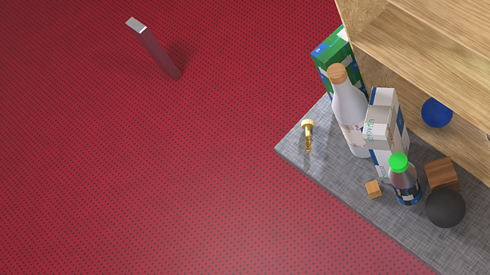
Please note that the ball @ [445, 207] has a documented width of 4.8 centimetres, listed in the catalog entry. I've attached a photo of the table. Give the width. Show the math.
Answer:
Real size = 4.8 cm (your figure)
Answer: 4.8 cm
